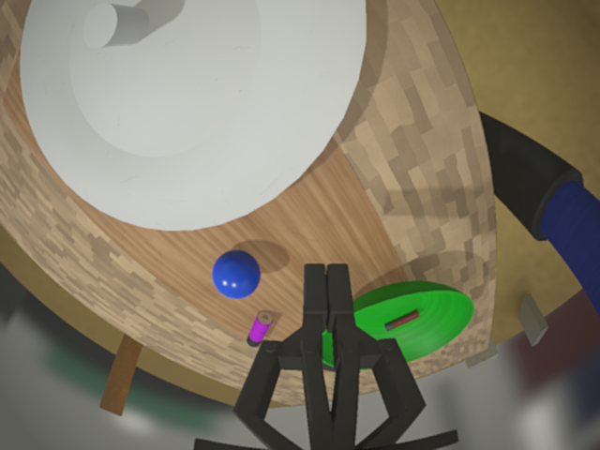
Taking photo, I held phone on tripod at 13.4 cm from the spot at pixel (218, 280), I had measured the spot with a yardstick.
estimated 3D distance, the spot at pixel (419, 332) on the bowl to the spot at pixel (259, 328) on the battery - 15 cm
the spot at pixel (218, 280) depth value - 13.4 cm
